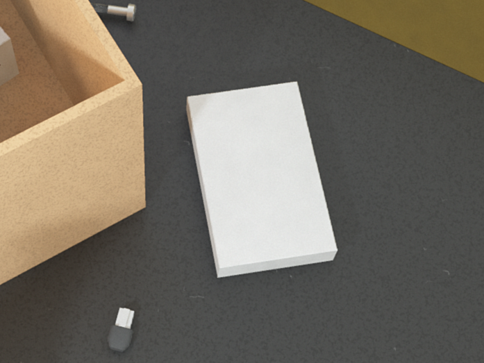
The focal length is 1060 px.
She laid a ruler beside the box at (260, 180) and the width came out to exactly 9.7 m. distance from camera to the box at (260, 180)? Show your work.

9.7 m can't be right, so I'll go by the picture.
True span: about 9.7 cm
Opposite edges: (201, 189), (317, 167)
Span in pixels = sqrt((317 - 201)^2 + (189 - 167)^2) = 118 px
Depth = focal length * true span / span in pixels = 1060 * 9.7 / 118 = 87.1 cm
